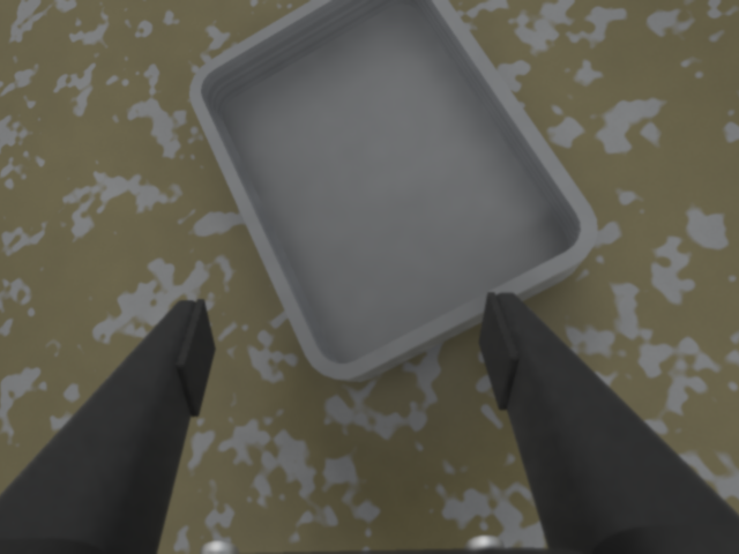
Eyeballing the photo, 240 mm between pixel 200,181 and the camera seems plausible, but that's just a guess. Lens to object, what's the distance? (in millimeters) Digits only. 187
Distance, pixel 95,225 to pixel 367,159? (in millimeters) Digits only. 102
